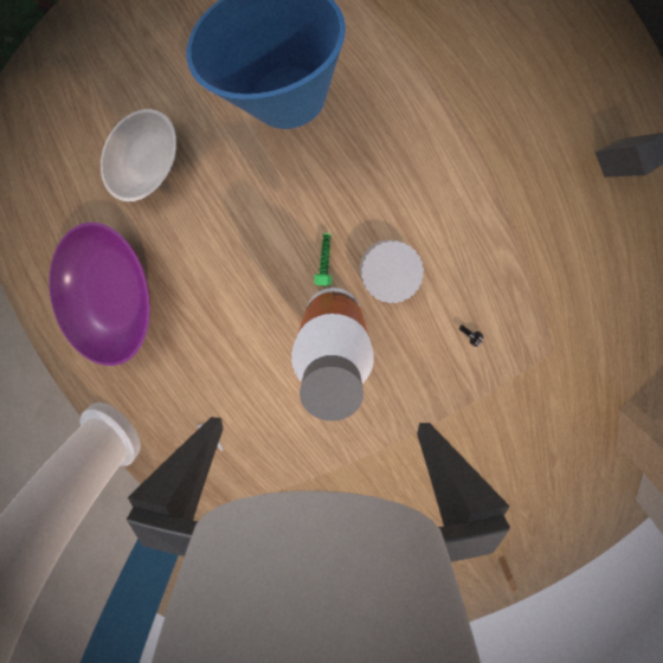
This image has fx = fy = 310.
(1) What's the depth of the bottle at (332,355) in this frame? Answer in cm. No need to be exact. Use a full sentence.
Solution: The bottle at (332,355) has a depth from the camera of 15 centimeters.
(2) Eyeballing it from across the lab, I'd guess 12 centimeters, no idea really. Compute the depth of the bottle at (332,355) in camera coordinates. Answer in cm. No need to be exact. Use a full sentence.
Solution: Relative to the camera, the bottle at (332,355) sits at a depth of 15 centimeters.
